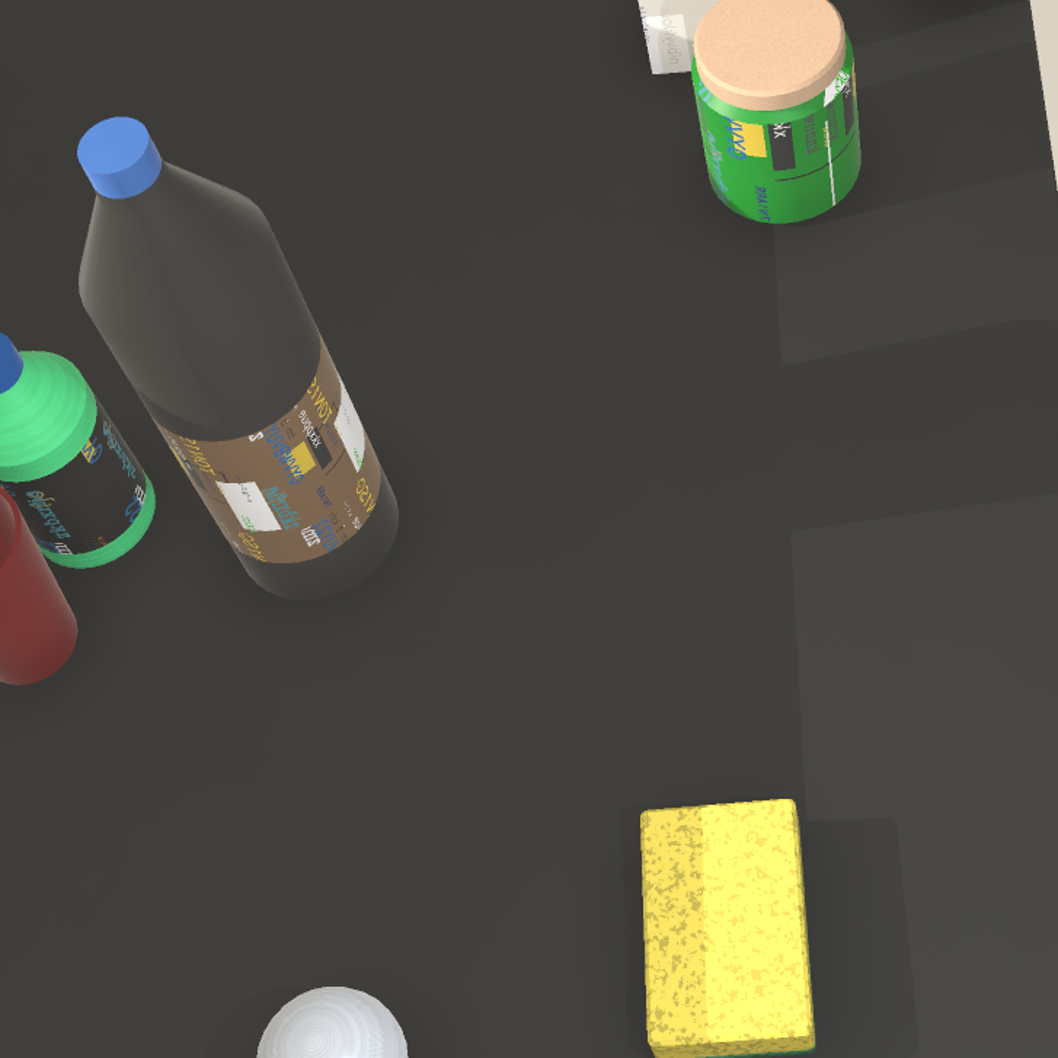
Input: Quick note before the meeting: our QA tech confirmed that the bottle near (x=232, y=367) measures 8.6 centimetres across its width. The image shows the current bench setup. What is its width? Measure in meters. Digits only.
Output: 0.086
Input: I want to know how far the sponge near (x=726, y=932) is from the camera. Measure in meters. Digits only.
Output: 0.945
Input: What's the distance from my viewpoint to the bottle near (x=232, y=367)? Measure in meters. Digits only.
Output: 0.927
